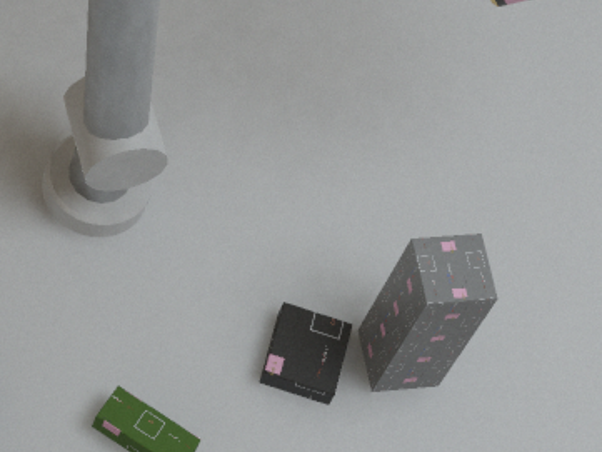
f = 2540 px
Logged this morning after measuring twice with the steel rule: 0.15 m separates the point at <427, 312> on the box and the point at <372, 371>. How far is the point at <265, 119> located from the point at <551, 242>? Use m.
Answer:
approximately 0.29 m
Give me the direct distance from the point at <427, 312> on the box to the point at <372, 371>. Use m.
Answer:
0.15 m
